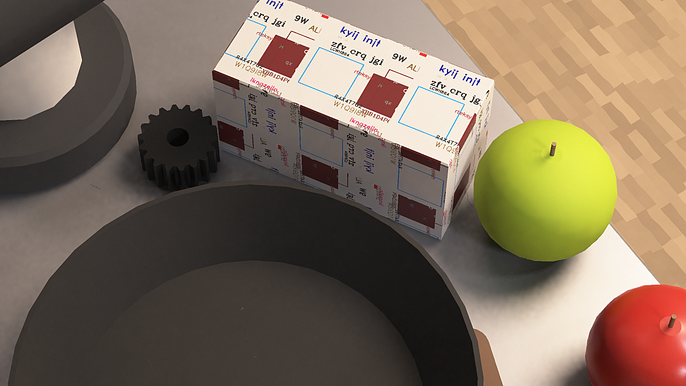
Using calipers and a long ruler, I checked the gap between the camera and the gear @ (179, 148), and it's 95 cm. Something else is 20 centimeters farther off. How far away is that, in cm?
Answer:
115 centimeters
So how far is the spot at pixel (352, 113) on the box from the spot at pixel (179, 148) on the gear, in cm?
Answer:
11.4 centimeters
